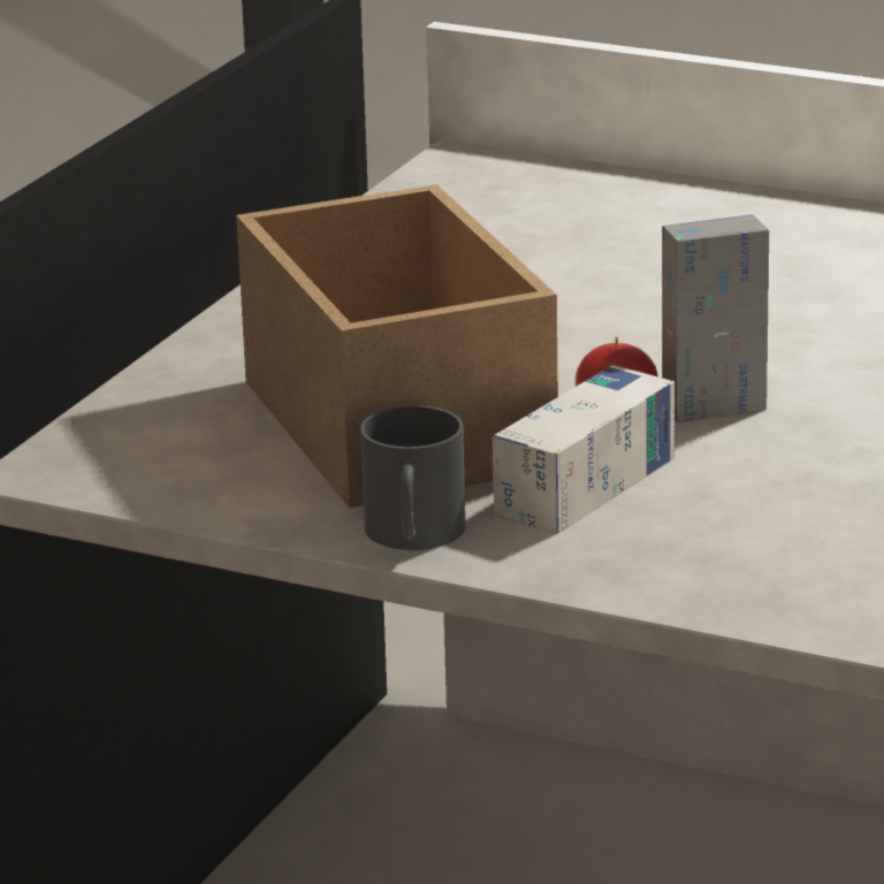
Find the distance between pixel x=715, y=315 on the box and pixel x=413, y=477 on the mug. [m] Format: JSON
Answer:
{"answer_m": 0.38}
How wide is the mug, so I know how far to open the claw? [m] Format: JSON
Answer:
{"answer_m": 0.09}
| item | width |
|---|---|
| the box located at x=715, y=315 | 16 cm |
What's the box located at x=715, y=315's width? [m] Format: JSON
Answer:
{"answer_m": 0.16}
